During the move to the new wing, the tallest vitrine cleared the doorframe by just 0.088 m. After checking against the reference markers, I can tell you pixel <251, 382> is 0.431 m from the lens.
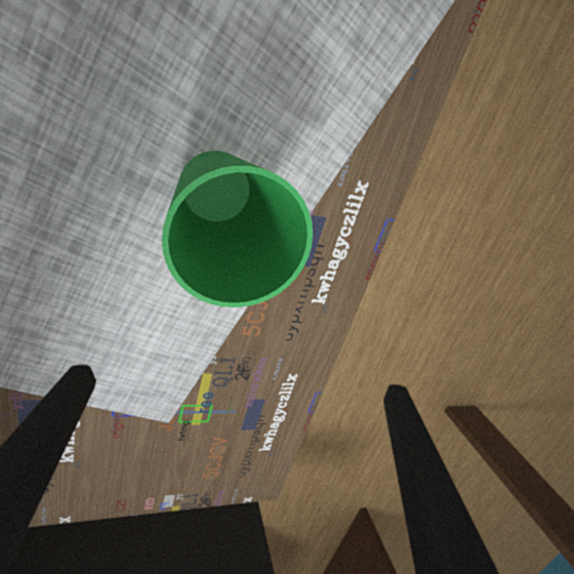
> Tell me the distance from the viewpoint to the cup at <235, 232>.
0.303 m
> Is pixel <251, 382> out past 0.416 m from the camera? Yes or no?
yes
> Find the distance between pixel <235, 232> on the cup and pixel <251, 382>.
0.202 m
